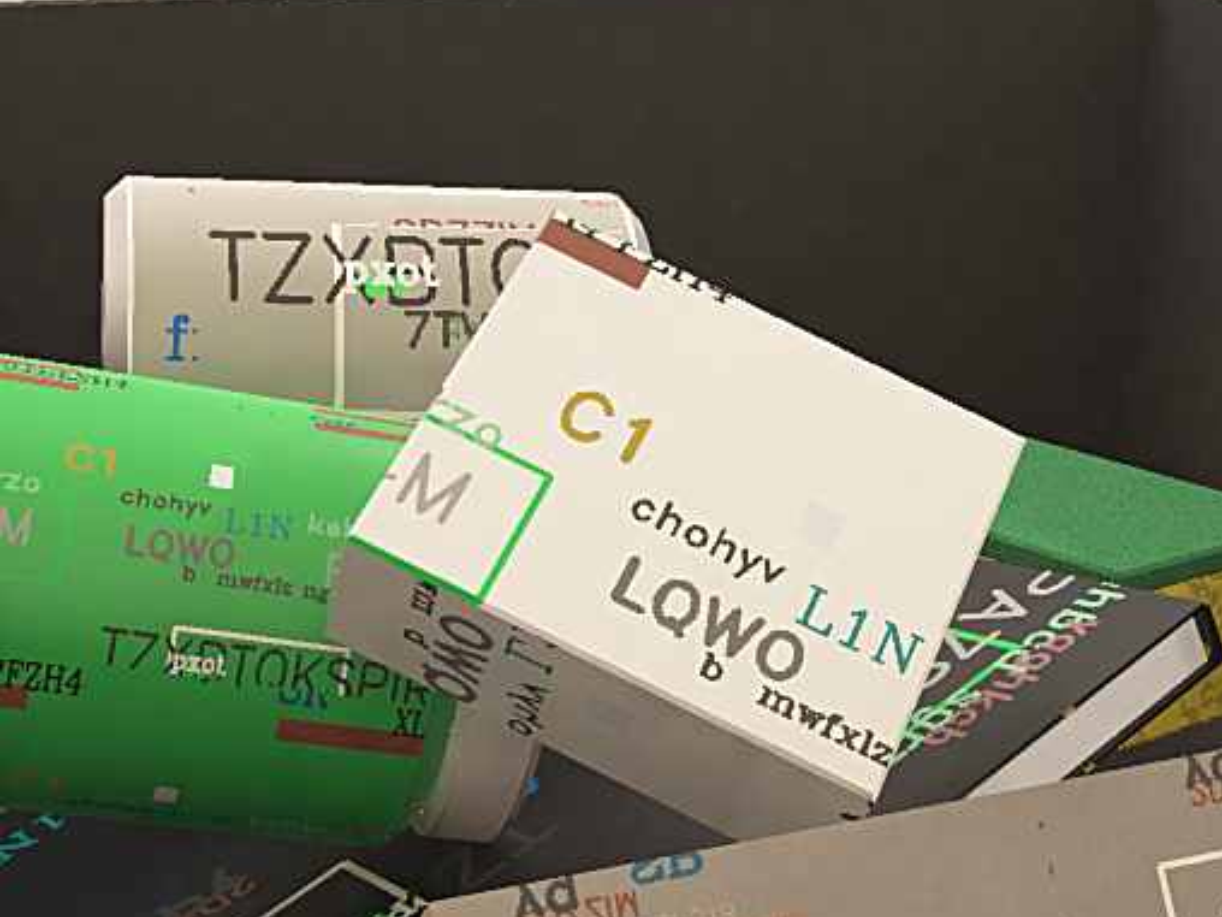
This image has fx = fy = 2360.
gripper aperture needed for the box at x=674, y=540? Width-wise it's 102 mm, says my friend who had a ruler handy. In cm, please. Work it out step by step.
Actual size ≈ 10.2 cm (from the question)
Answer: 10.2 cm
